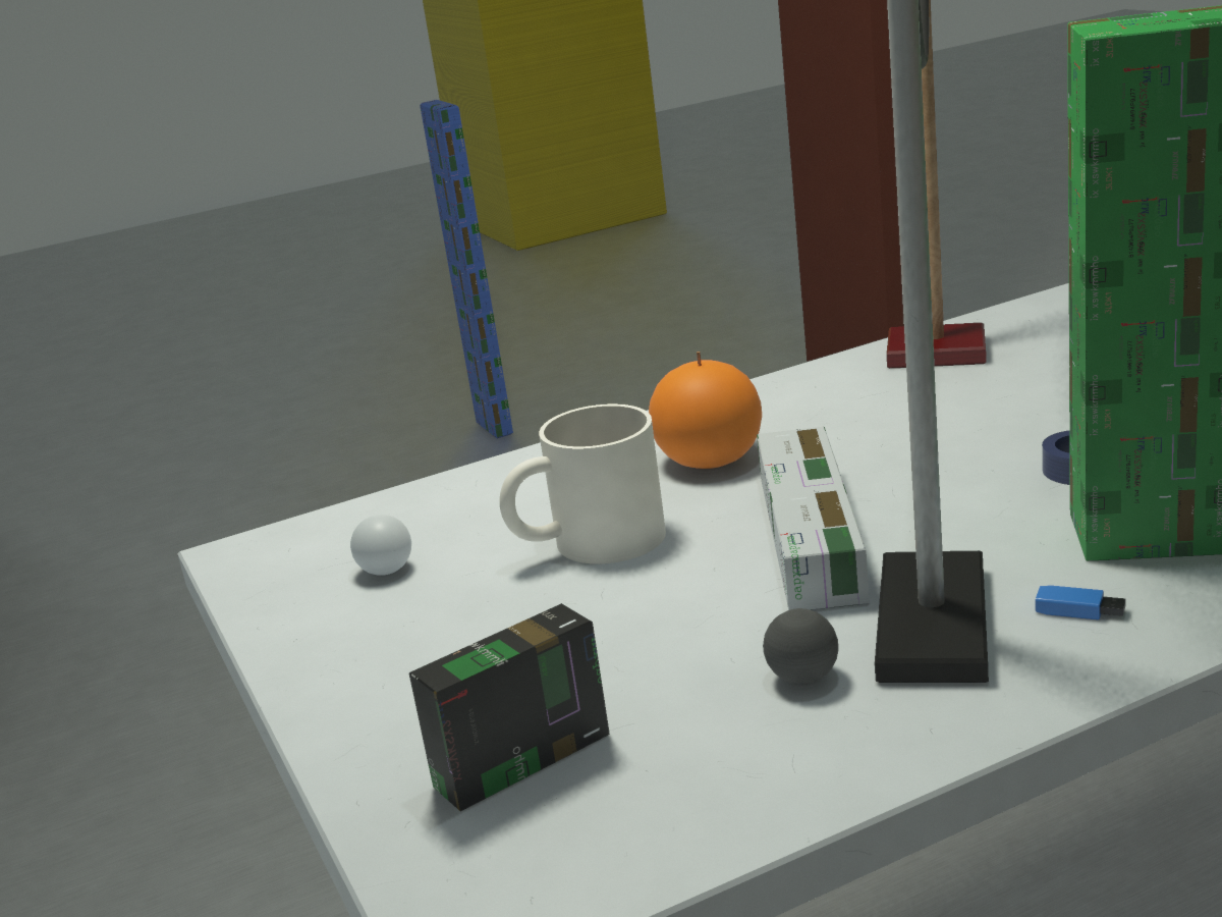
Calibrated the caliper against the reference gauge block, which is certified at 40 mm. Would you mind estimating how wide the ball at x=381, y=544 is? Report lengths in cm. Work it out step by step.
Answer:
Depth: about 94.3 cm
Endpoints: (350, 545), (410, 545)
Apparent size = 410 - 350 = 60 px
Focal length: about 1460 px
Physical size = depth * apparent size / focal length = 94.3 * 60 / 1460 = 3.9 cm
